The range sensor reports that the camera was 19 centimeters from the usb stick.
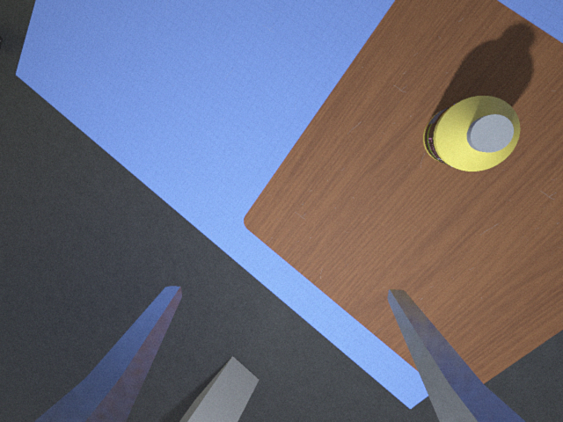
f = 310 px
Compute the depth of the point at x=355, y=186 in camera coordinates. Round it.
Approx. 43 centimeters
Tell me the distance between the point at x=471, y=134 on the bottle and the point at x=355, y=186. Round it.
Approx. 19 centimeters
